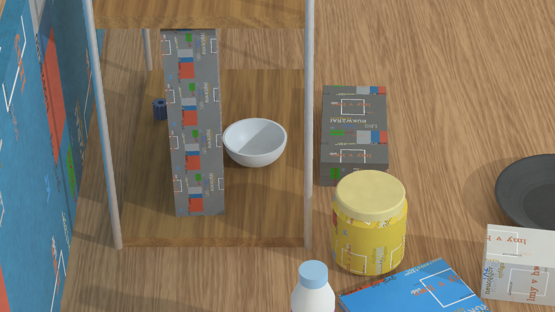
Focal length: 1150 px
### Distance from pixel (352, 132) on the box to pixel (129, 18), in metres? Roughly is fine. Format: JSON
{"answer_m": 0.4}

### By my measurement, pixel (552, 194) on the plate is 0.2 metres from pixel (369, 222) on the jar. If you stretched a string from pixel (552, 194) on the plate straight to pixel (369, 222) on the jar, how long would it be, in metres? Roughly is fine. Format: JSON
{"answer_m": 0.2}

